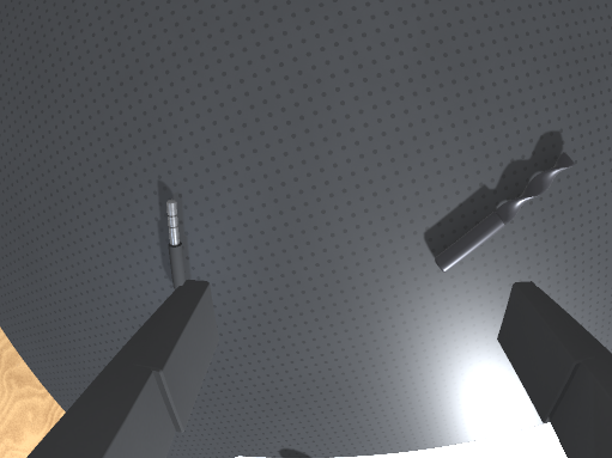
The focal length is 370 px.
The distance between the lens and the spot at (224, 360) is 27 cm.
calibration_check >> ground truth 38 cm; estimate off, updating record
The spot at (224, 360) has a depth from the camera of 38 cm.
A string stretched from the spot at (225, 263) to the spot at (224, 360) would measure 12 cm.
